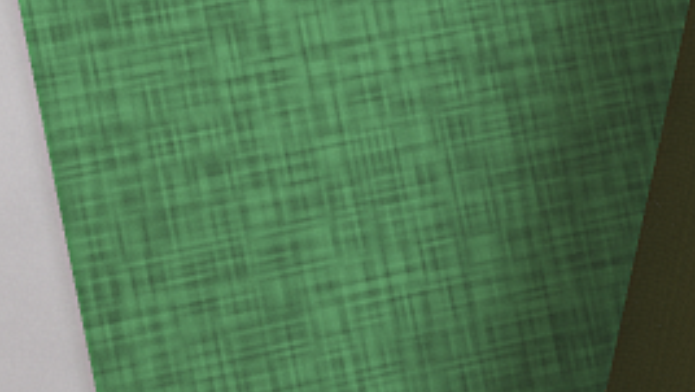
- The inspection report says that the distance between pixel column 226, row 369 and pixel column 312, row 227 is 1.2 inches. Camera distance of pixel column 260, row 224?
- approx. 8.1 inches
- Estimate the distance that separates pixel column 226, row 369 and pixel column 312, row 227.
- 1.2 inches
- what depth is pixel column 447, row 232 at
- approx. 8.2 inches
